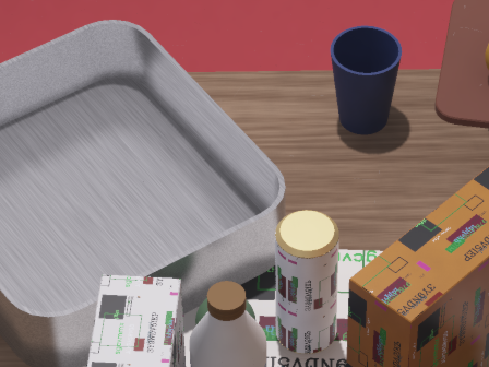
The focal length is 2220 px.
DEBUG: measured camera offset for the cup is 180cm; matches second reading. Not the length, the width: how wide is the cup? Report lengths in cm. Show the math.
Distance ≈ 180.0 cm (given)
Edges: (334, 80), (395, 80)
Span in the image = 395 − 334 = 61 px
Physical span = distance × span in the image ÷ focal length = 180.0 × 61 ÷ 2220 = 4.9 cm
